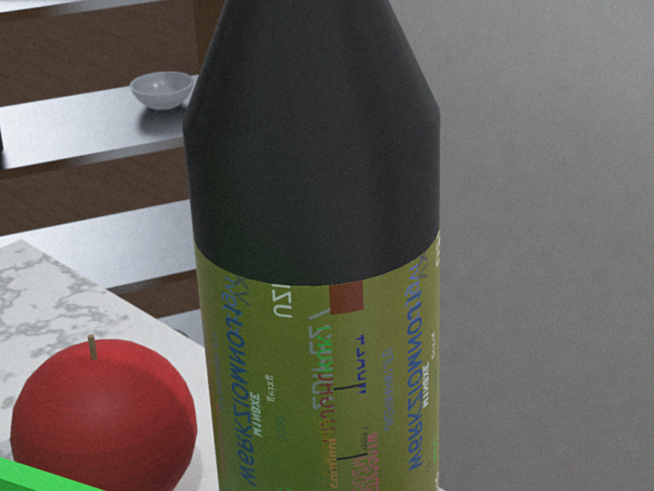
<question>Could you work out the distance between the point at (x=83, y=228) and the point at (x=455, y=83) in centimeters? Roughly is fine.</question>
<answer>99</answer>
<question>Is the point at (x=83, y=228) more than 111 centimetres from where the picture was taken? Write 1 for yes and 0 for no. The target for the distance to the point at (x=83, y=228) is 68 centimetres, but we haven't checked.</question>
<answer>1</answer>
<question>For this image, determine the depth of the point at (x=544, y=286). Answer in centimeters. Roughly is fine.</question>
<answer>73</answer>
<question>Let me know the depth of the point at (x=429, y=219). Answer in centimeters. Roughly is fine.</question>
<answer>35</answer>
